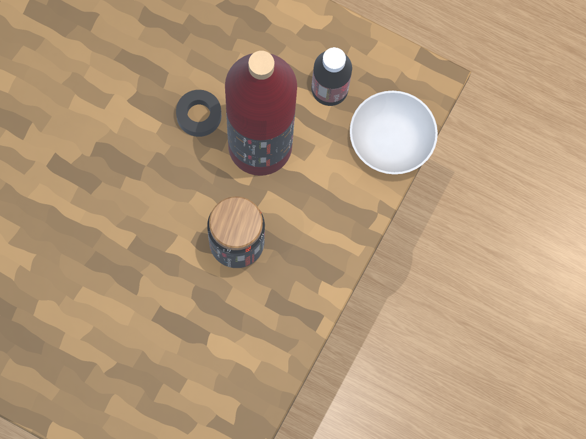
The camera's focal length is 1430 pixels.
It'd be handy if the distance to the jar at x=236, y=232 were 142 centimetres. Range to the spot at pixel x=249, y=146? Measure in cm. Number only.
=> 184
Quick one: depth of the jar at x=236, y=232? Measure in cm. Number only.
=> 182
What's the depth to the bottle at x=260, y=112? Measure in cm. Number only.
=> 172
